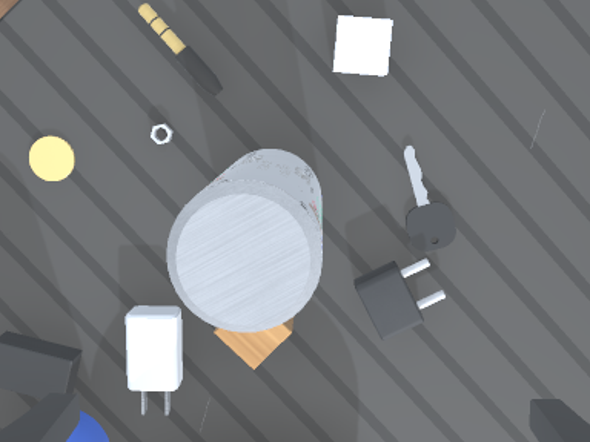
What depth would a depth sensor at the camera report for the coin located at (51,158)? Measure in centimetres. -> 36cm
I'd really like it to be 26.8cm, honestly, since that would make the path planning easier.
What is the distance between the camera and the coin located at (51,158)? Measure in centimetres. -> 36cm
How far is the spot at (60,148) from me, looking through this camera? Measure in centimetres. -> 35.9cm
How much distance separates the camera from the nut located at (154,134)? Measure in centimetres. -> 35.3cm
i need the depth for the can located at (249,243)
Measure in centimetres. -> 22.9cm
